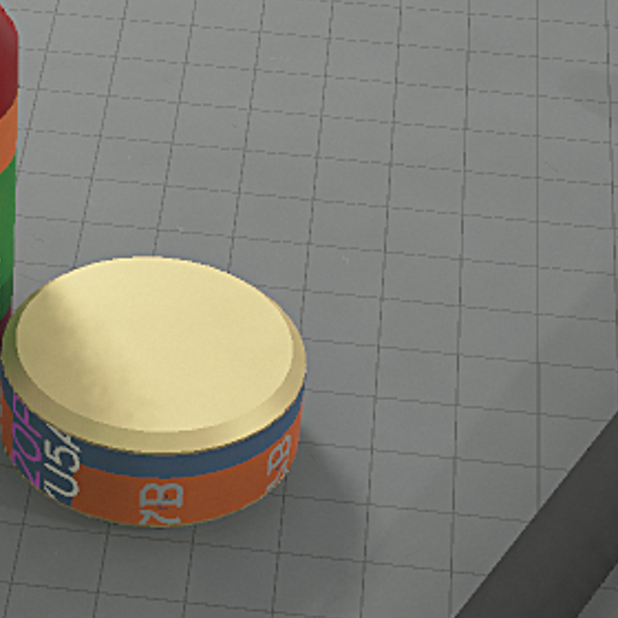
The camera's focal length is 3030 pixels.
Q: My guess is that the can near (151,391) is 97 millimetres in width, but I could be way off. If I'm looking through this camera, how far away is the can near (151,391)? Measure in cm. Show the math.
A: Actual size ~ 8.3 cm
Edge pixels: (1, 391), (303, 391)
Size in pixels = 303 - 1 = 302 px
Distance from the camera = focal length * actual size / size in pixels = 3030 * 8.3 / 302 = 83.3 cm
